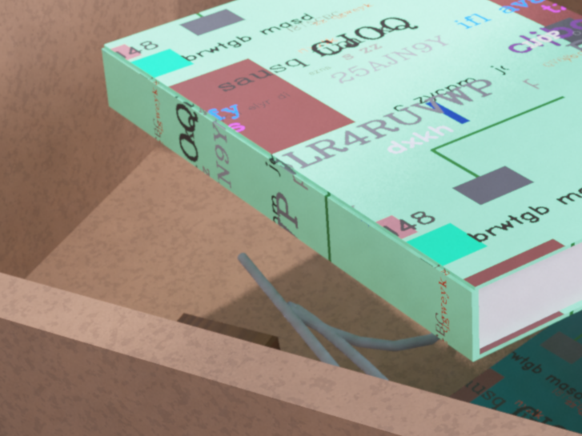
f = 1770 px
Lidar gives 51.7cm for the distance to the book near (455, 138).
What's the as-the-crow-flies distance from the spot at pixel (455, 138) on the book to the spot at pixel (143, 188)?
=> ~24cm
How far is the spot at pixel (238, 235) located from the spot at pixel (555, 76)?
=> ~18.7cm
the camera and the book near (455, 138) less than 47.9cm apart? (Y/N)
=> N
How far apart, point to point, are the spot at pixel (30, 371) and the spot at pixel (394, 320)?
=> ~20.1cm
